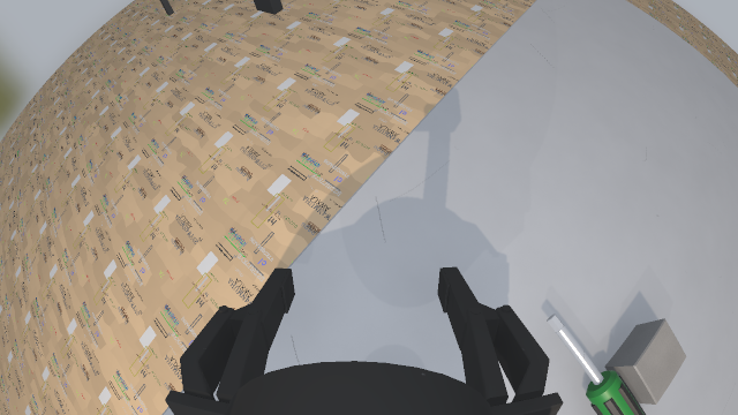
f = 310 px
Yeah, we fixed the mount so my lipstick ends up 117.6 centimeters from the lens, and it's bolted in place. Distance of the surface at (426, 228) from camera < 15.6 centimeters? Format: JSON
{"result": false}

